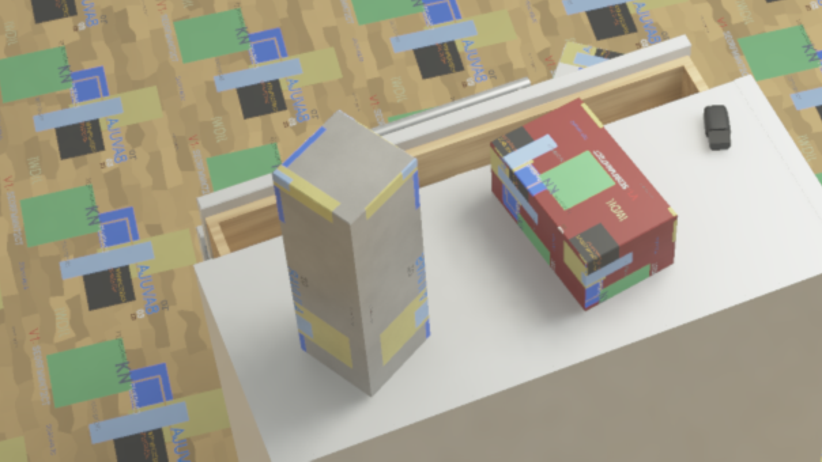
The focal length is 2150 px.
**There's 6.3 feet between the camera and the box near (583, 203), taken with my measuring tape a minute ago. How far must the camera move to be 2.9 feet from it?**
That comes to 3.4 feet.

